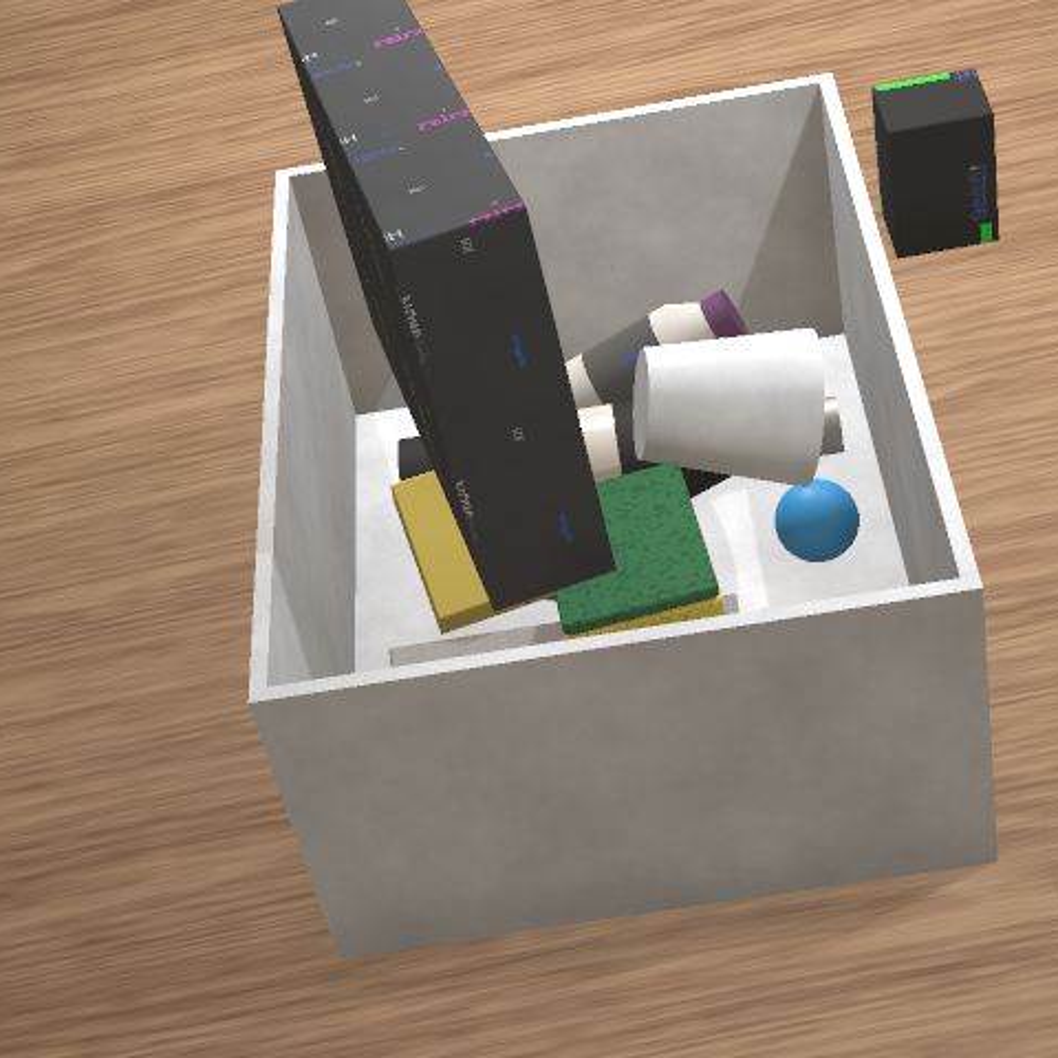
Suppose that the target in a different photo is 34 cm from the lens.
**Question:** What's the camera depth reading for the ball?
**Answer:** approximately 117.1 cm

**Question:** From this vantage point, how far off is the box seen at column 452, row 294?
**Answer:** approximately 94 cm

